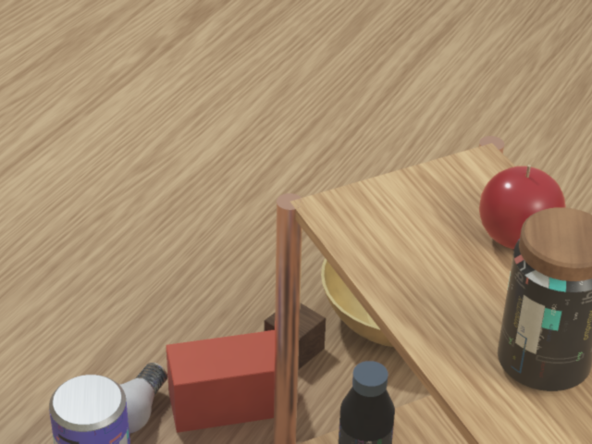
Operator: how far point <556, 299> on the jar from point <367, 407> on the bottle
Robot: 12.7 inches
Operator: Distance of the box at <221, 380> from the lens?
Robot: 48.5 inches
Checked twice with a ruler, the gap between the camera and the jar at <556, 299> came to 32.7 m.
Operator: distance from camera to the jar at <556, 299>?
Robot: It looks closer to 32.7 inches, so I'd double-check that 32.7 m.
